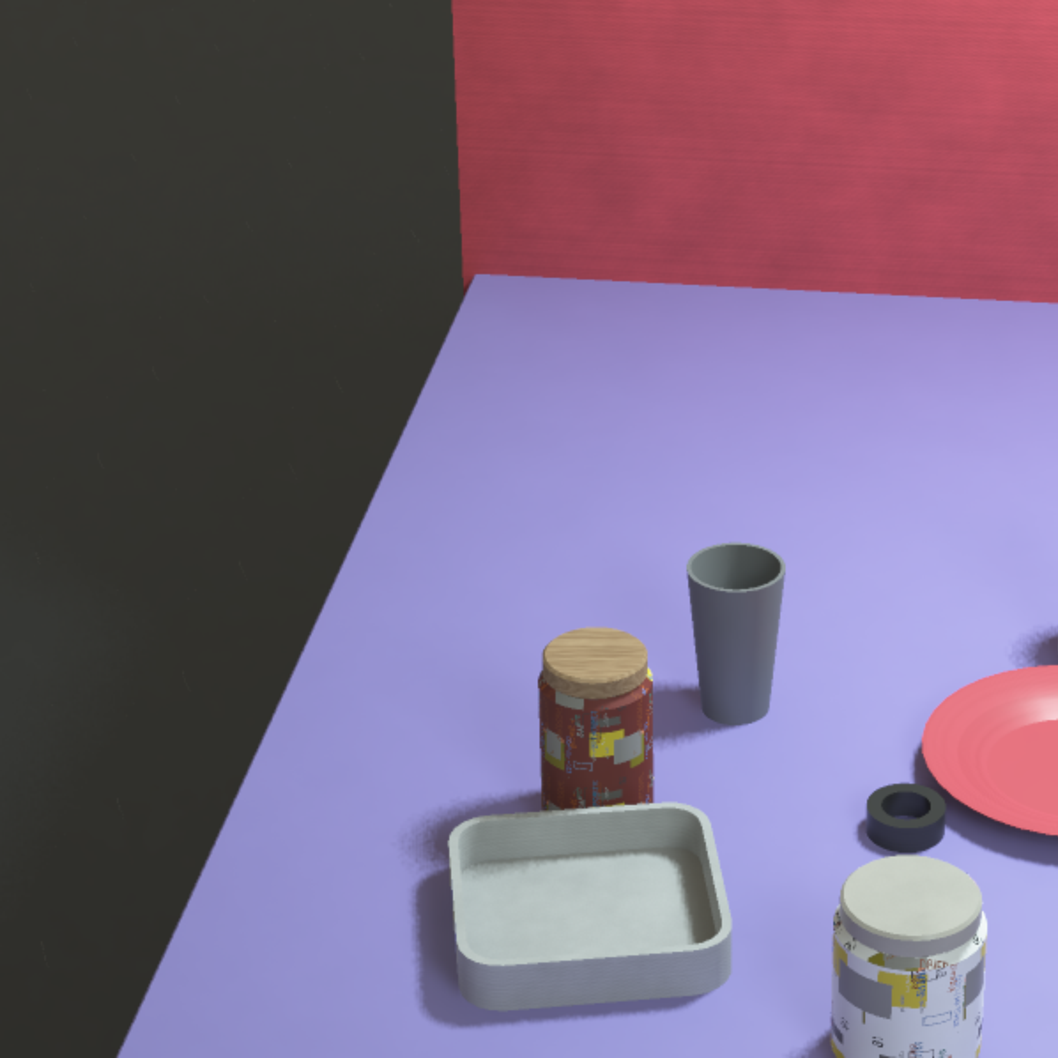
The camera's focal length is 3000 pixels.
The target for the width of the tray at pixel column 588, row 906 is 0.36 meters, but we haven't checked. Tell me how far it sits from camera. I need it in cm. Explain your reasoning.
Physical span ≈ 16.8 cm
Endpoints: (453, 916), (724, 894)
Span in pixels = √((724 − 453)² + (916 − 894)²) = 272 px
Distance = focal length × physical span ÷ span in pixels = 3000 × 16.8 ÷ 272 = 185.3 cm
